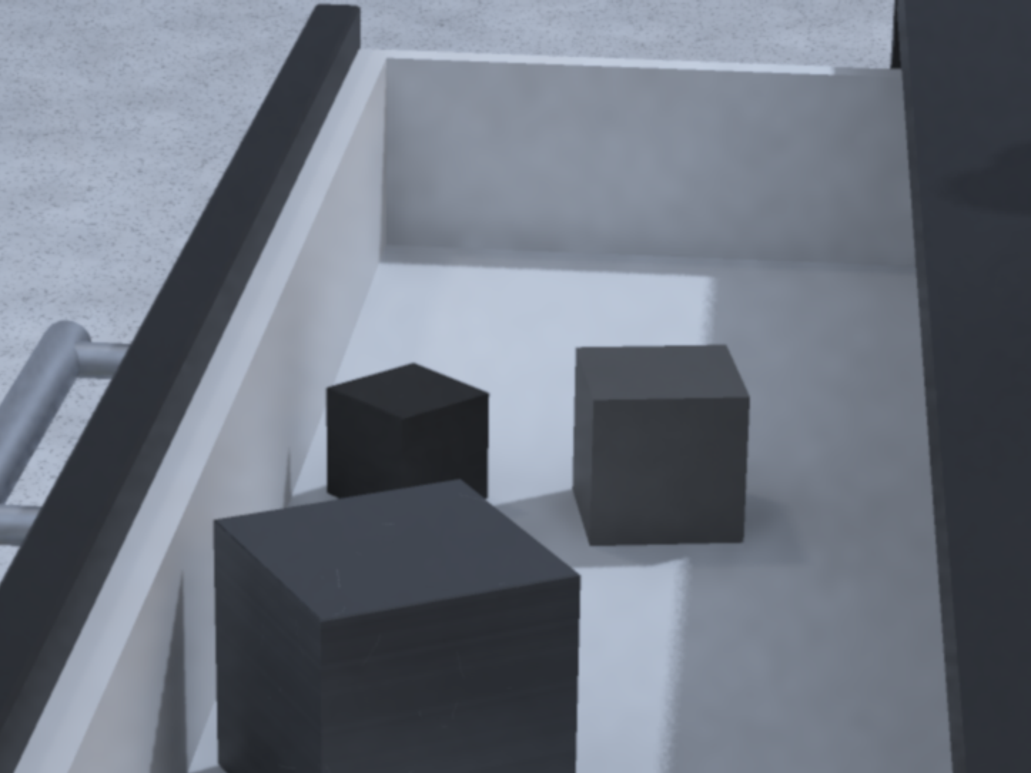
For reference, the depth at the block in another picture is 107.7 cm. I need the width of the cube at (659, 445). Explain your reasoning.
Depth ≈ 75.4 cm
Endpoints: (573, 445), (747, 445)
Size in the image = 747 - 573 = 174 px
Focal length ≈ 3550 px
True size = depth × size in the image / focal length = 75.4 × 174 / 3550 = 3.7 cm
